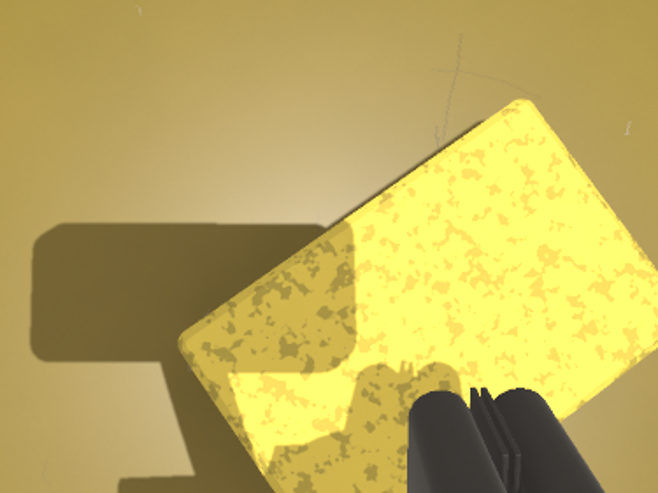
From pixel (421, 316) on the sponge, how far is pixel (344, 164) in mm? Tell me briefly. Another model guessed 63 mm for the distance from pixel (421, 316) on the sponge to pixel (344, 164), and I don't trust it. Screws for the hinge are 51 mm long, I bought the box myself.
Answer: Looks like 52 mm.
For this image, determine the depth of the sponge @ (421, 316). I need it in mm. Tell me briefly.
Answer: 180 mm, roughly.
